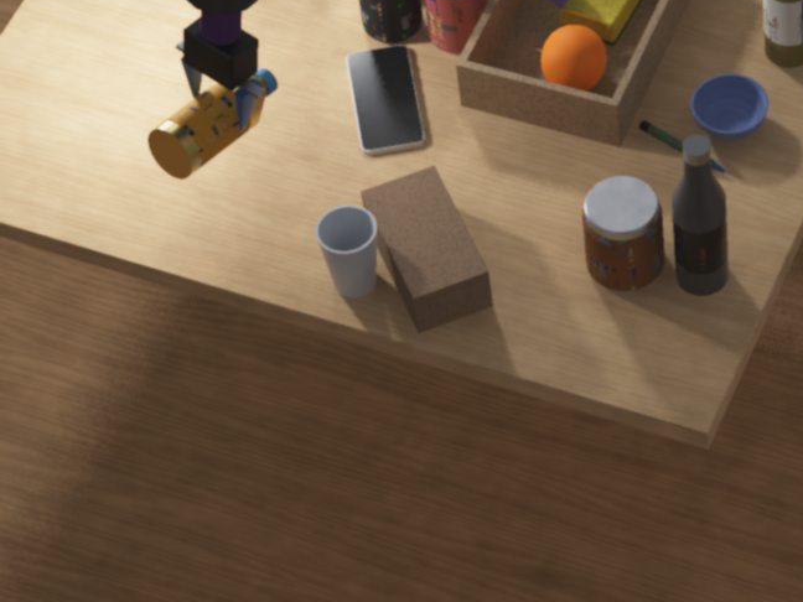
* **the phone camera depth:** 3.95 meters.
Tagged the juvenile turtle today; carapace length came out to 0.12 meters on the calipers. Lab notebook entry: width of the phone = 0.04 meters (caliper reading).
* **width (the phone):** 0.04 meters.
